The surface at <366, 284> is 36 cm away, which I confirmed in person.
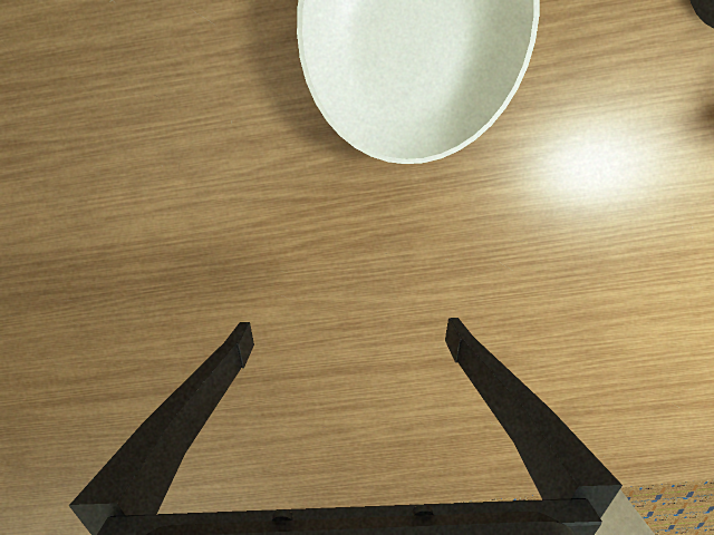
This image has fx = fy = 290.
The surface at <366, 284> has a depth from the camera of 36 cm.
